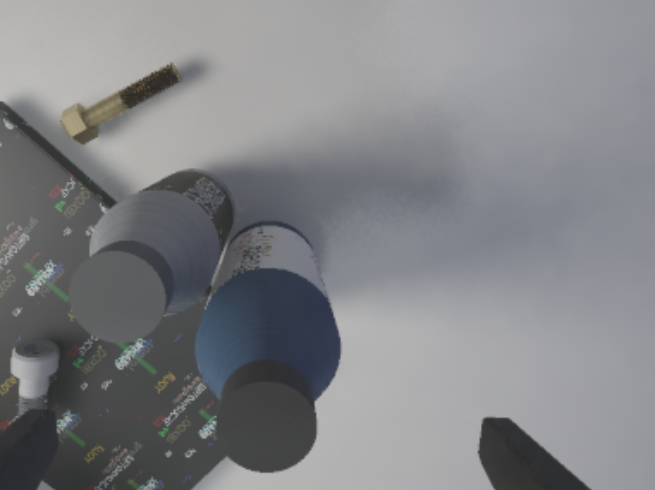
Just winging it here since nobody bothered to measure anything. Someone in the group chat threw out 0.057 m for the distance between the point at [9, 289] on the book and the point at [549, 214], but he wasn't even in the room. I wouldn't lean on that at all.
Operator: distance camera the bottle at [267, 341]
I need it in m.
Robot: about 0.161 m
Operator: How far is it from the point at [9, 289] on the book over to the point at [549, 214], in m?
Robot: about 0.325 m
